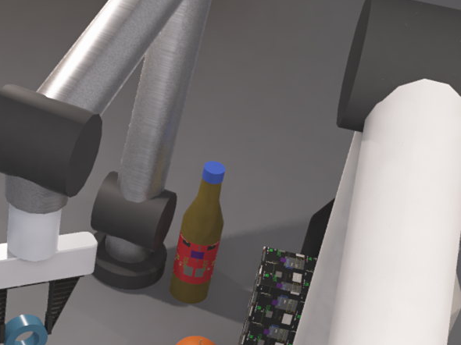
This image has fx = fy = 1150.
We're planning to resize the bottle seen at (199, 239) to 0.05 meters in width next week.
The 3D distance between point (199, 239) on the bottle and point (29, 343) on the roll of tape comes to 0.35 meters.
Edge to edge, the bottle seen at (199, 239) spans 0.06 meters.
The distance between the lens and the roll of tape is 1.42 meters.
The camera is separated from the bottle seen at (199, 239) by 1.66 meters.
